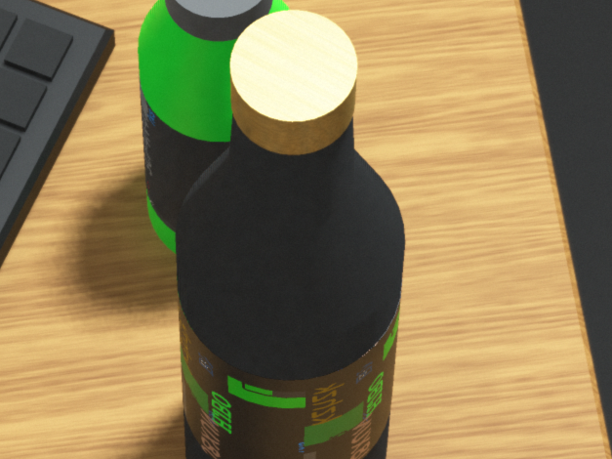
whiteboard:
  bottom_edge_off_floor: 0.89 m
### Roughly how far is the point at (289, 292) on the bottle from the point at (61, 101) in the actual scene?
Approximately 0.205 m

